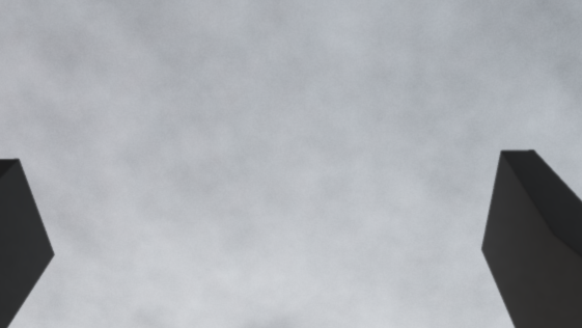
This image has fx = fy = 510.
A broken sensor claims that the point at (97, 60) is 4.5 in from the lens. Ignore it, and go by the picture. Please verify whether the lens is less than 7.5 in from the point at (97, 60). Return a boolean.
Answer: False
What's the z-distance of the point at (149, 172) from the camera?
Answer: 11.7 in
